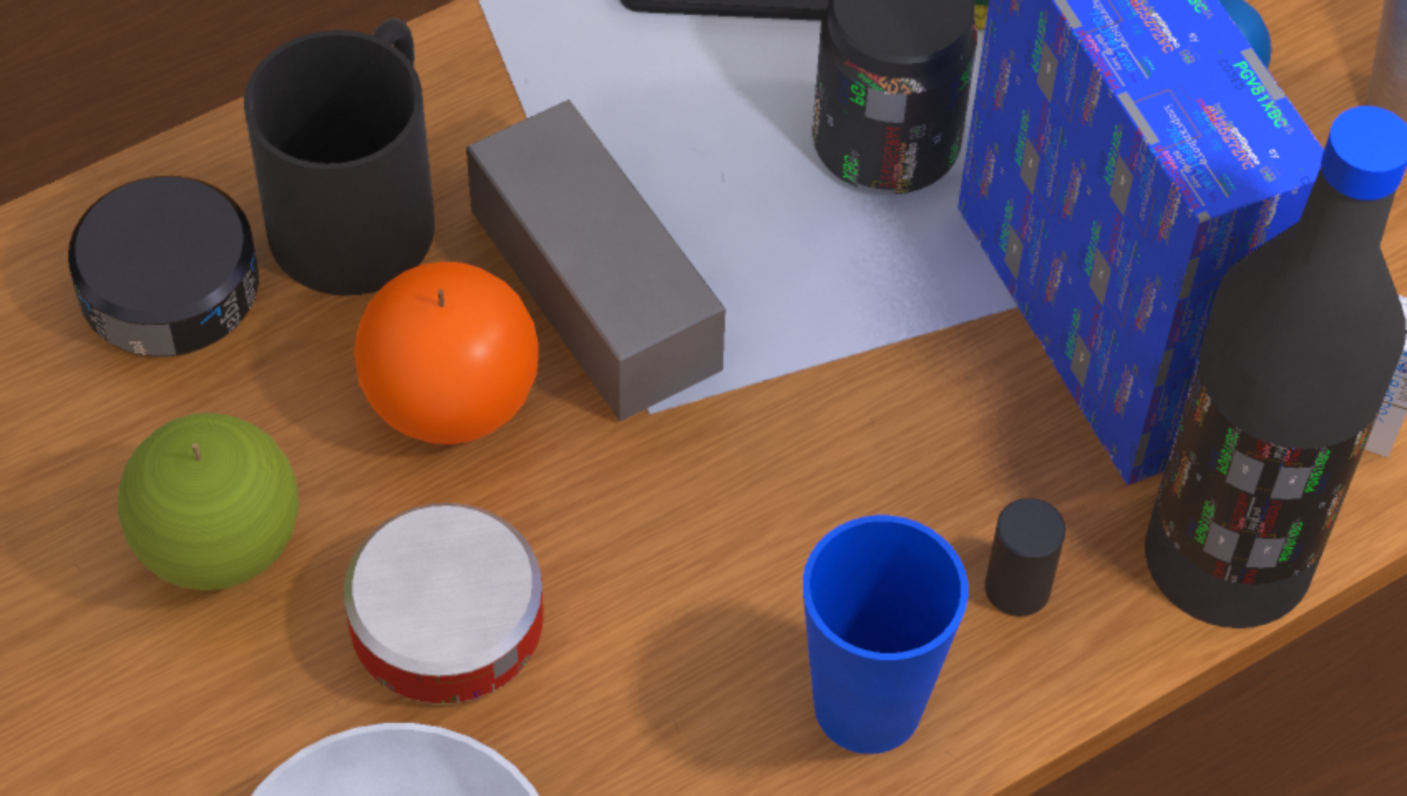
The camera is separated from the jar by 1.335m.
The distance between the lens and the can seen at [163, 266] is 1.334m.
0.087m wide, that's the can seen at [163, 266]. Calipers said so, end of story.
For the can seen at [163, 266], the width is 0.087m.
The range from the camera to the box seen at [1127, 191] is 1.256m.
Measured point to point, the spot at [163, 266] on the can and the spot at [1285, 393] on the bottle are 0.542m apart.
